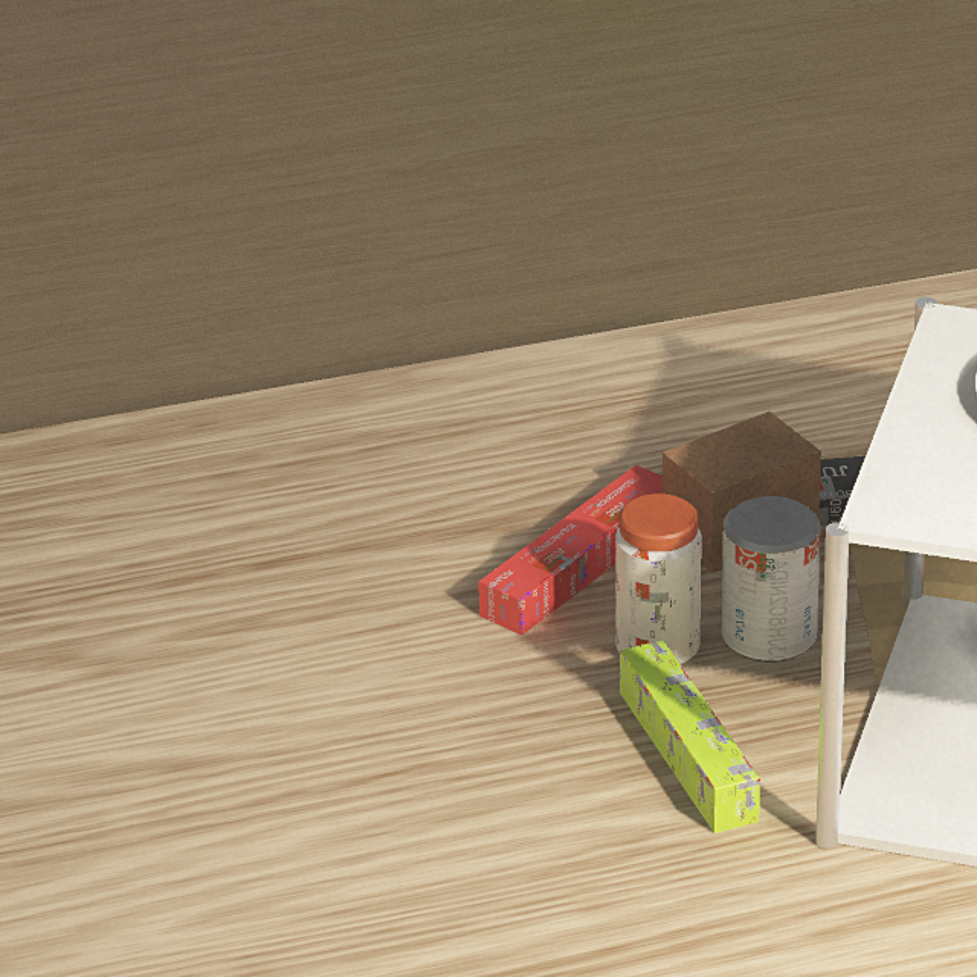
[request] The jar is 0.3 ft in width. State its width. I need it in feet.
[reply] No need to estimate: it's 0.3 ft.
